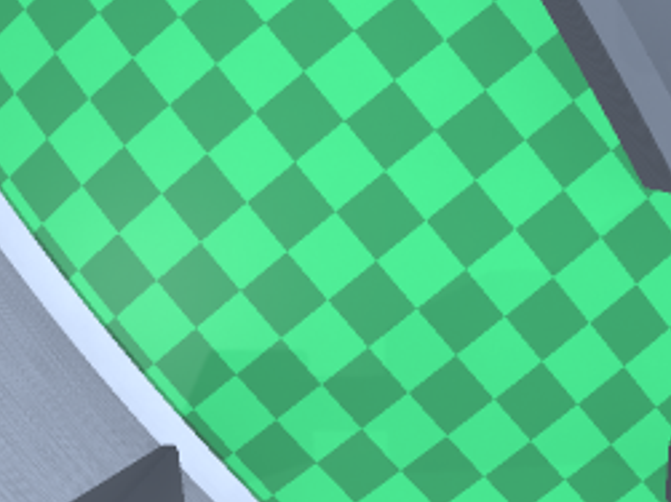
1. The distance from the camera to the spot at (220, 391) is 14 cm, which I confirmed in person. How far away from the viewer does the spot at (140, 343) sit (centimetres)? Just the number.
14
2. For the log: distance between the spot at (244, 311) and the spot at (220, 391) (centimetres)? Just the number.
1.6
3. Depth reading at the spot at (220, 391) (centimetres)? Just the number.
14
